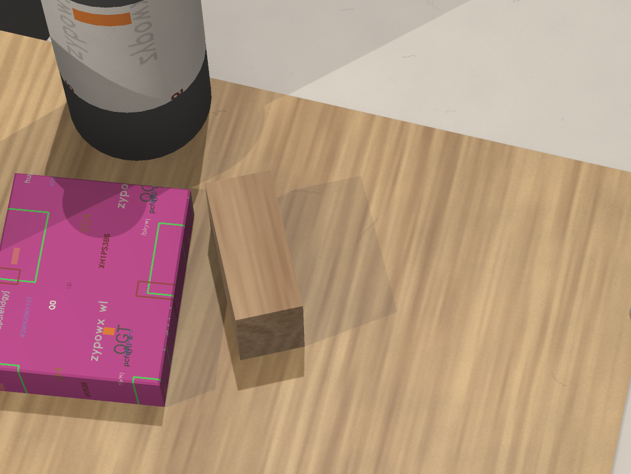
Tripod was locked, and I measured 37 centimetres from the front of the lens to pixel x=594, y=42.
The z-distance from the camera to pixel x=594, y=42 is 37 centimetres.
